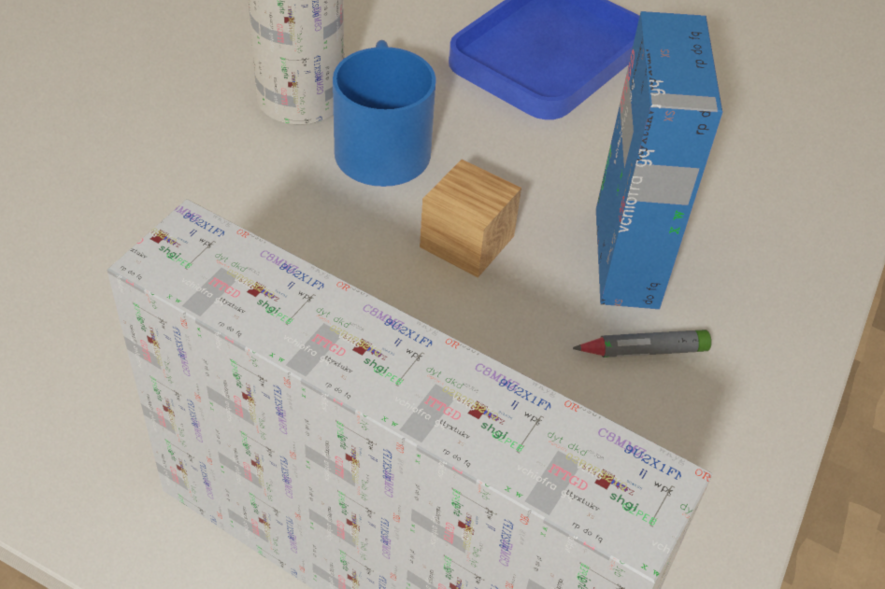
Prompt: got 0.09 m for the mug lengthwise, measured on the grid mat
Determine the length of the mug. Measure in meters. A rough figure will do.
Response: 0.09 m

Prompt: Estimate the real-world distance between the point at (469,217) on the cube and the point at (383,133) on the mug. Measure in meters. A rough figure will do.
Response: About 0.08 m

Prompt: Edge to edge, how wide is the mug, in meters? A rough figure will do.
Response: About 0.06 m

